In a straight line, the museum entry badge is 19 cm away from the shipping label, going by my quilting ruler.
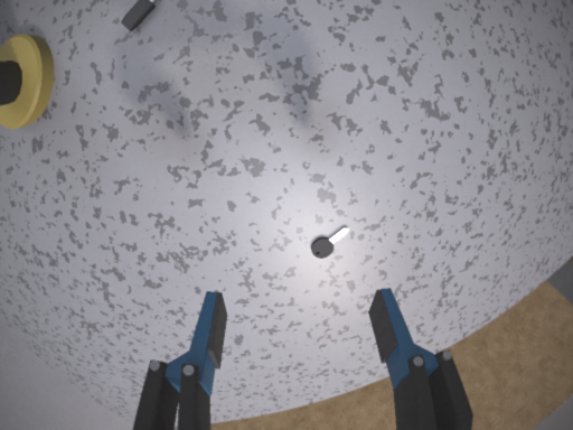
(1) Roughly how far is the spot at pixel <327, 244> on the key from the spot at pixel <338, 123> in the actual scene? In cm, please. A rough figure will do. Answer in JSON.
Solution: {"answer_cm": 11}
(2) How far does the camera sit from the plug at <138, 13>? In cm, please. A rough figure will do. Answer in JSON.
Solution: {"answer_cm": 14}
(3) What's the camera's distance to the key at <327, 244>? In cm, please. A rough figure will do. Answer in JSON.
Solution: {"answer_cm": 24}
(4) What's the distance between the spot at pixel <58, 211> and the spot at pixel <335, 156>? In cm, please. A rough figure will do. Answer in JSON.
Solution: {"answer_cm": 28}
